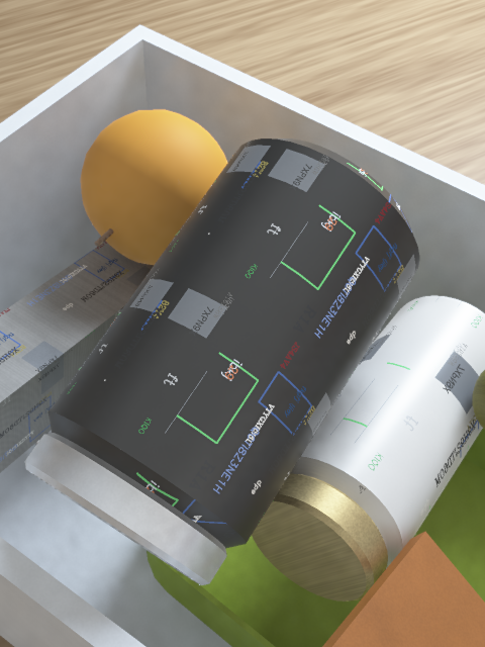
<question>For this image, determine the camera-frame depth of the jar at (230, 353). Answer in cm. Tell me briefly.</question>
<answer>Roughly 26.2 centimeters from the viewpoint.</answer>
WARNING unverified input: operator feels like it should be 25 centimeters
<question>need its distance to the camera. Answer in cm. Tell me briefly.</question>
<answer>Roughly 26.2 centimeters from the viewpoint.</answer>
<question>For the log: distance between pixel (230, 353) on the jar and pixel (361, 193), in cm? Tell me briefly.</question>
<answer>Looks like 7.1 centimeters.</answer>
